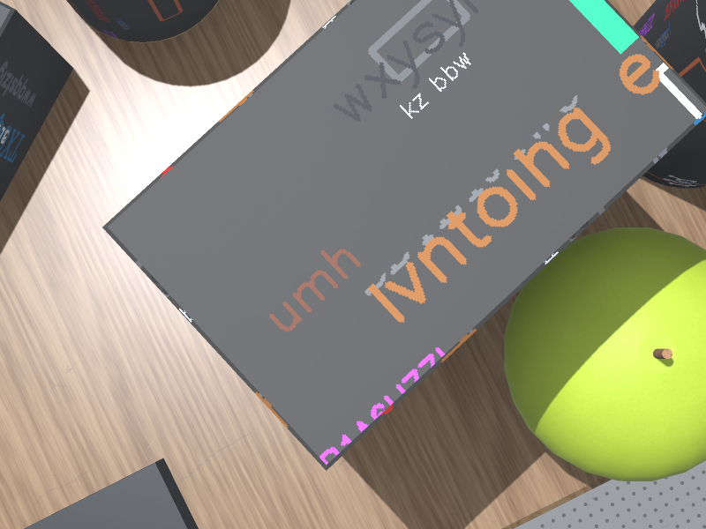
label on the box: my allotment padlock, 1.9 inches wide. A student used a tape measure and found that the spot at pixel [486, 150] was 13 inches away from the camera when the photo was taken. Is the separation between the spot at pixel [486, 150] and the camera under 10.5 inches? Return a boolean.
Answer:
false
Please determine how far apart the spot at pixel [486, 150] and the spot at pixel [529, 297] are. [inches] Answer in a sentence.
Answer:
I get 6.3 inches.
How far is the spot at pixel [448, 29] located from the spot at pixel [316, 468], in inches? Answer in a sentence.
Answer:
It comes to 9.9 inches.
